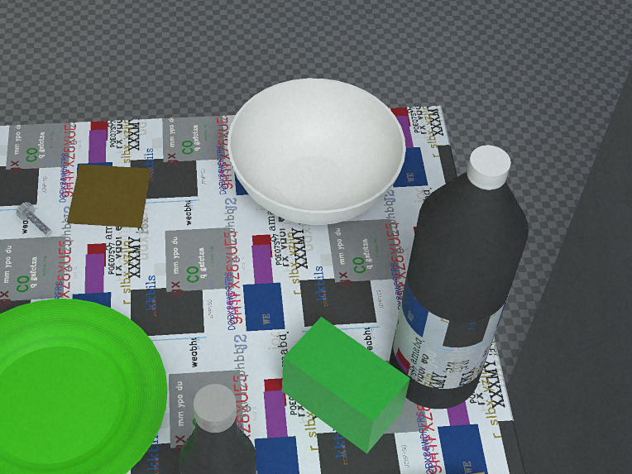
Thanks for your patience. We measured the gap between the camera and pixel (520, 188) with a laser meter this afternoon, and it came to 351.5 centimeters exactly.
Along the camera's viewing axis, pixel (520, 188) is 351.5 centimeters out.
